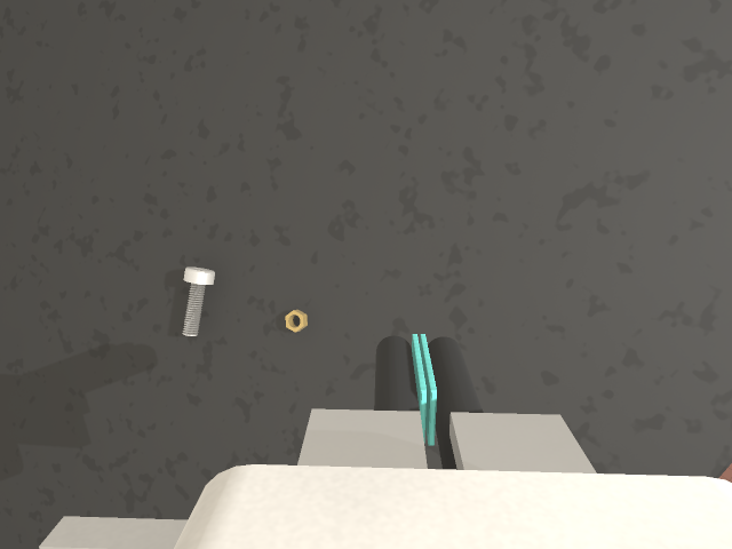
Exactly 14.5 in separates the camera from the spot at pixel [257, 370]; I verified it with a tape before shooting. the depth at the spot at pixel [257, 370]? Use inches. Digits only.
14.5

